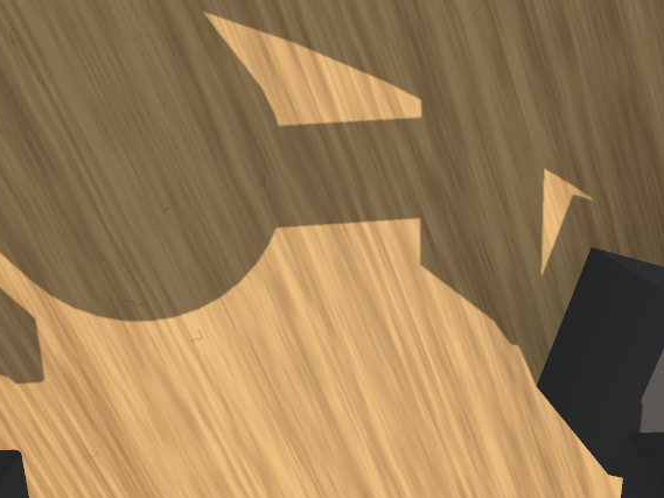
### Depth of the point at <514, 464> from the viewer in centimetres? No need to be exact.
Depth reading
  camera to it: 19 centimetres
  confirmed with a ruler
That's given as 19 centimetres.

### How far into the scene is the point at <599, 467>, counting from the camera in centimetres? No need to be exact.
The camera is 19 centimetres from the point at <599, 467>.

